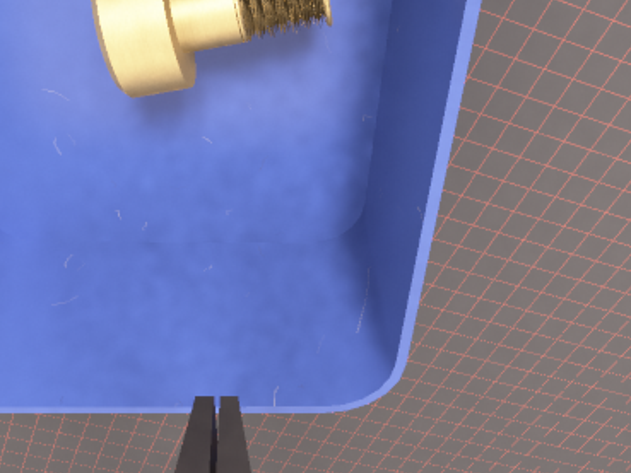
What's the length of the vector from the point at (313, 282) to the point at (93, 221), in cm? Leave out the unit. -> 8
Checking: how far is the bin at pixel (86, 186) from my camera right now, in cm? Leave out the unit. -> 27.3
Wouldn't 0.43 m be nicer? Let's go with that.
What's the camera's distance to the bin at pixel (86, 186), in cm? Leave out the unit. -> 27.3
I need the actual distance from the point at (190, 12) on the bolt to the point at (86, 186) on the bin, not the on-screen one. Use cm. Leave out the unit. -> 9.1
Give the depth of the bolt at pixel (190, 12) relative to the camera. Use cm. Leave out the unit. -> 20.6
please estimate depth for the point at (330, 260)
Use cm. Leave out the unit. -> 28.8
